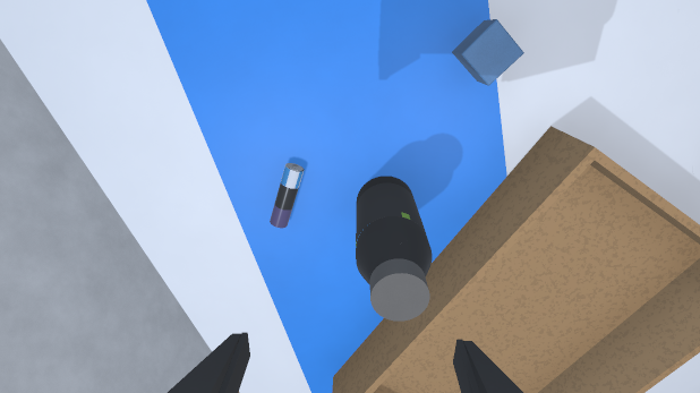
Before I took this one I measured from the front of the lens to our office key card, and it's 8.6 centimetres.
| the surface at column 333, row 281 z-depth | 33 centimetres |
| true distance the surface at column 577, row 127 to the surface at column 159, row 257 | 34.8 centimetres |
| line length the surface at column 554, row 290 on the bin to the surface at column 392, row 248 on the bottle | 20.2 centimetres |
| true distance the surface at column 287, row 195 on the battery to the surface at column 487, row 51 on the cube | 16.6 centimetres |
